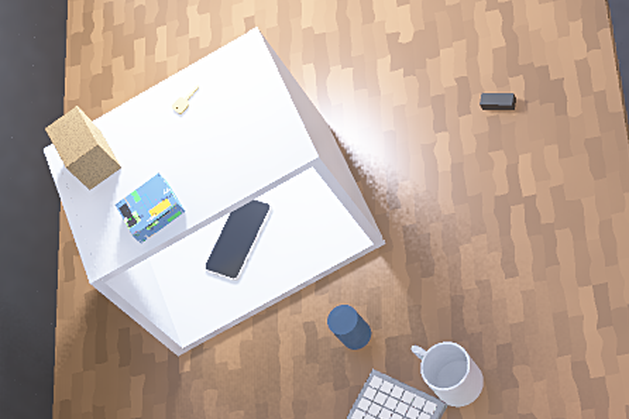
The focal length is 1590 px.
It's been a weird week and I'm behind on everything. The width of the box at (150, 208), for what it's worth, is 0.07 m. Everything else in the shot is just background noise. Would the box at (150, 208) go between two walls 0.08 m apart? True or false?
True.
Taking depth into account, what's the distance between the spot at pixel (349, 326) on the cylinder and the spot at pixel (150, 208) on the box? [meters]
0.31 m.
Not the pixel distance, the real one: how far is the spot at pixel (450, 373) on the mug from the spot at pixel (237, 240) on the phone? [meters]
0.38 m.
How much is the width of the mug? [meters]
0.08 m.
